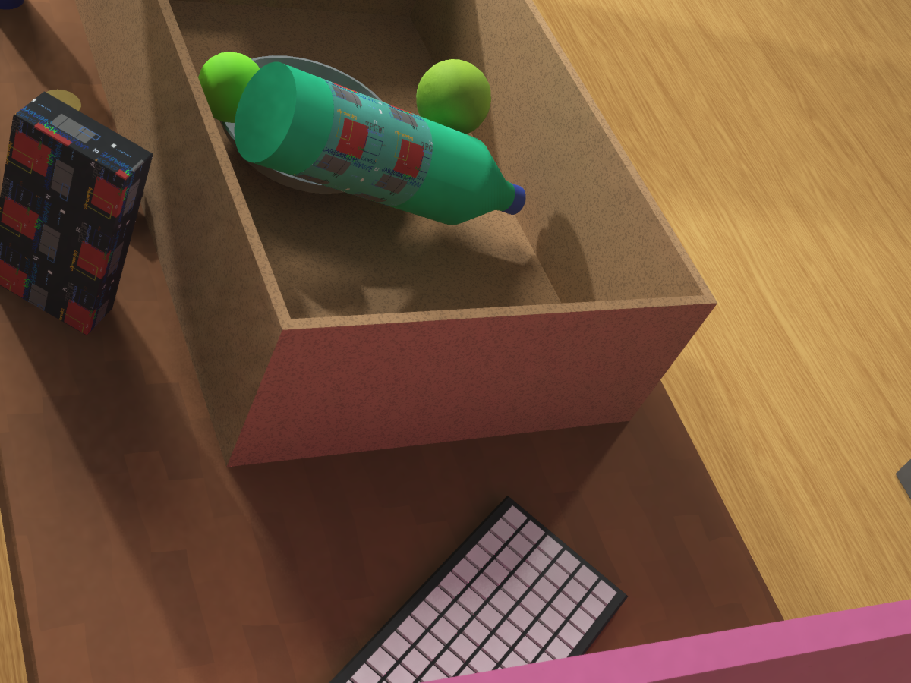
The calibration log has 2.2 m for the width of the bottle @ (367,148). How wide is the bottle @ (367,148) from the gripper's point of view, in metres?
That 2.2 m doesn't fit this picture. I'd estimate 0.085 m.

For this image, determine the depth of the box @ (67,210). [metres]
~1.001 m

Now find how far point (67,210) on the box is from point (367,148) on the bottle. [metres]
~0.271 m

